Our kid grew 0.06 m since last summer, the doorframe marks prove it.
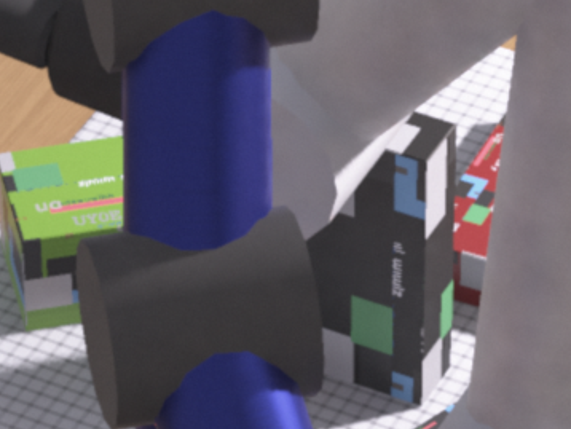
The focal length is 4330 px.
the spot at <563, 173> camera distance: 1.98 m
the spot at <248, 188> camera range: 1.68 m
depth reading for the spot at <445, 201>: 2.31 m
